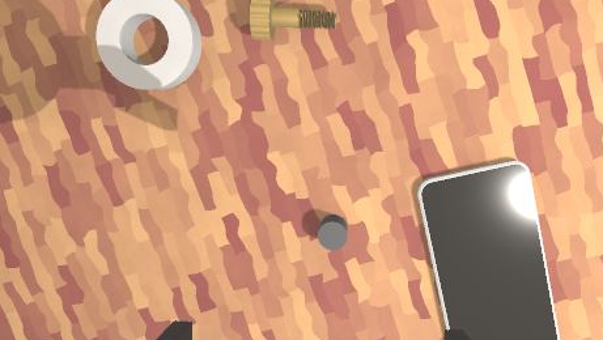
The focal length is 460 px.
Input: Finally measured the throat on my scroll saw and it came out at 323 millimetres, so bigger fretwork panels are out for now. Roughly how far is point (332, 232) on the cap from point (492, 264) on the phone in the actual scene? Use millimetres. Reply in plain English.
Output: In the real scene, point (332, 232) on the cap and point (492, 264) on the phone are separated by 110 millimetres, point to point.
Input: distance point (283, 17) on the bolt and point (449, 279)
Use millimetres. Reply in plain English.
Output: Between point (283, 17) on the bolt and point (449, 279), the distance is 204 millimetres.
